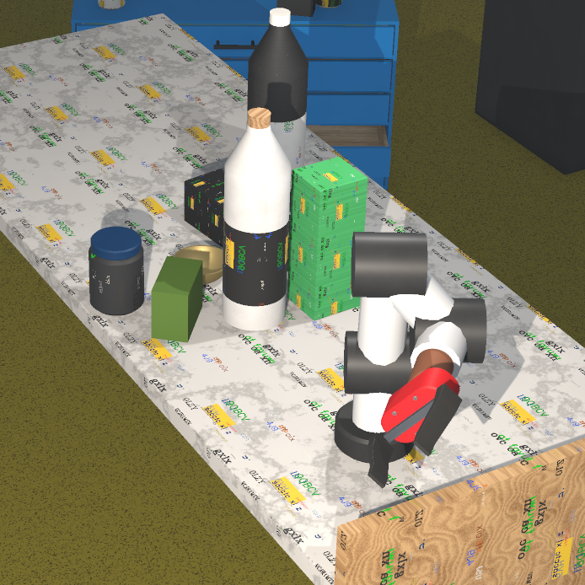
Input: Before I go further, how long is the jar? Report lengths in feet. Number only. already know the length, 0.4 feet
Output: 0.4
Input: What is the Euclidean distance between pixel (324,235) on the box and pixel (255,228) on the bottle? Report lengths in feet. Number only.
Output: 0.3
